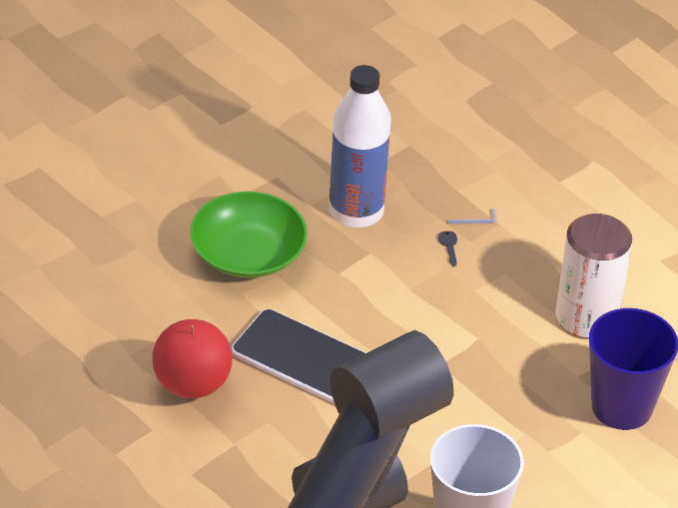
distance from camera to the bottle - 9.4 feet
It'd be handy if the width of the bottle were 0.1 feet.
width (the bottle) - 0.2 feet
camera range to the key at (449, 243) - 9.6 feet
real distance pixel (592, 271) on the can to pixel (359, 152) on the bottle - 0.9 feet
